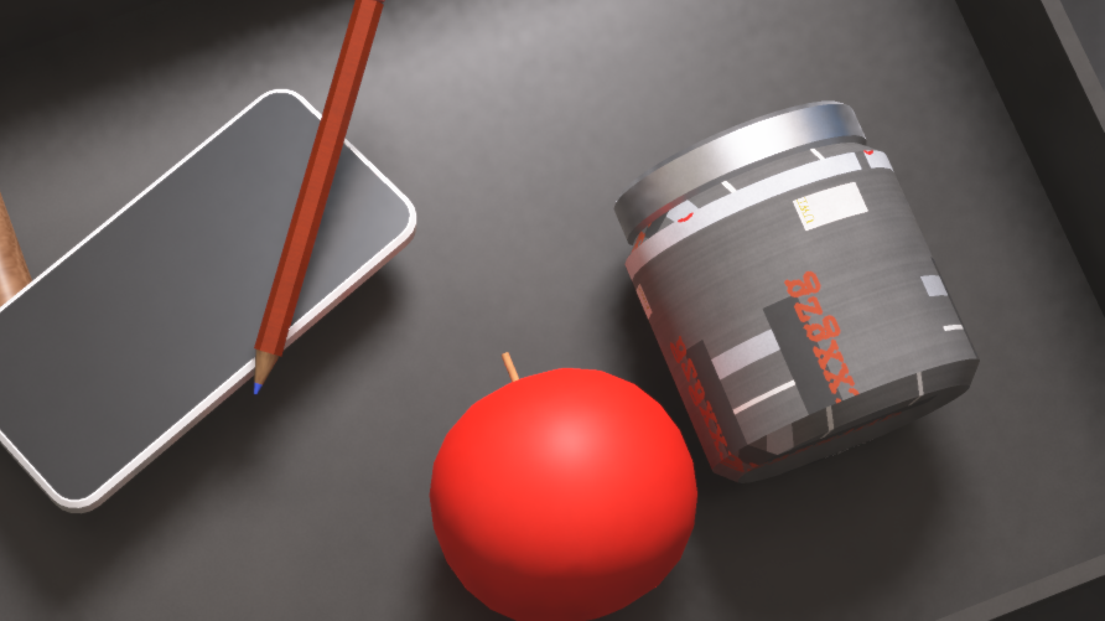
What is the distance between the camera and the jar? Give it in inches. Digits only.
33.4
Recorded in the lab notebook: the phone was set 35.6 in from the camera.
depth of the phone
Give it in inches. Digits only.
35.6
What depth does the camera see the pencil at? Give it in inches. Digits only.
35
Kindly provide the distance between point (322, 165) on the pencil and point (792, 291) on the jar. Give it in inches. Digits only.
6
